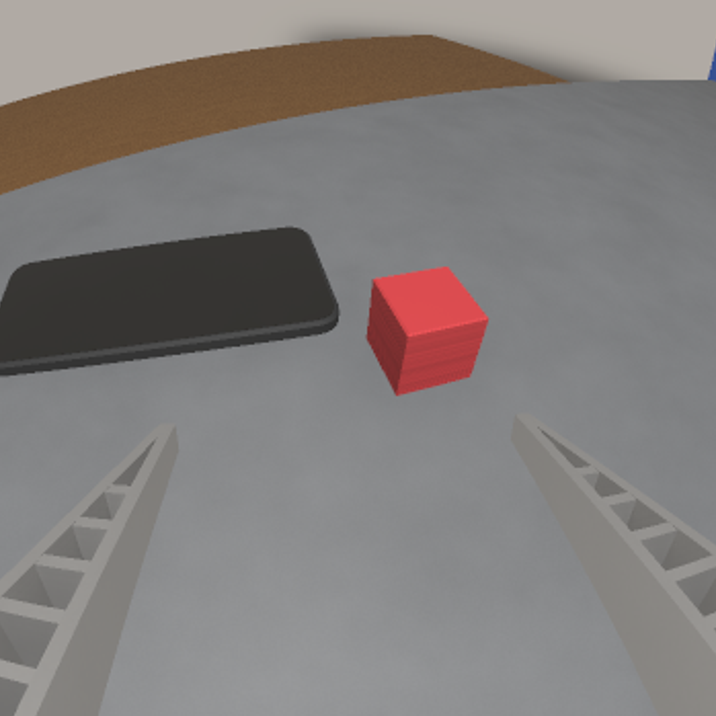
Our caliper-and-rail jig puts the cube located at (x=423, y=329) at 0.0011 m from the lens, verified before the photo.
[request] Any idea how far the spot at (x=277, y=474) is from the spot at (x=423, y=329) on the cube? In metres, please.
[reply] About 0.069 m
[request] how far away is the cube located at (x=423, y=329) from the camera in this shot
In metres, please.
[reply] Roughly 0.171 m. The 0.0011 m figure must have the wrong number or unit.
